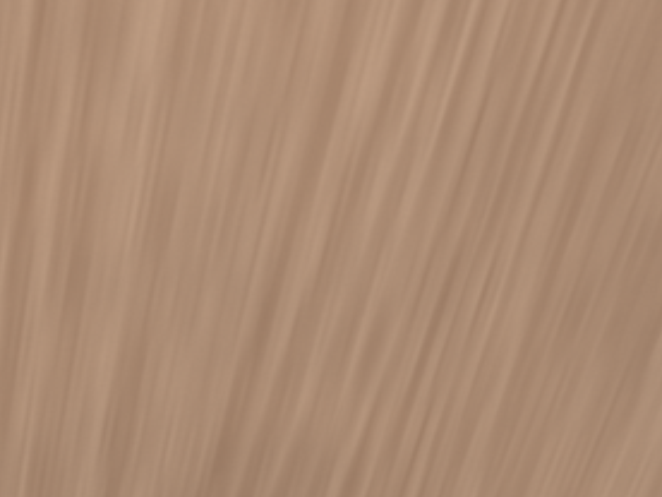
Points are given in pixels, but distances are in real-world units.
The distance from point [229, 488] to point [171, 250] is 2.2 in.
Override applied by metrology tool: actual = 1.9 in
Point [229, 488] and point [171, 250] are 1.9 in apart.
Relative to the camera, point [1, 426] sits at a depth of 7.4 in.
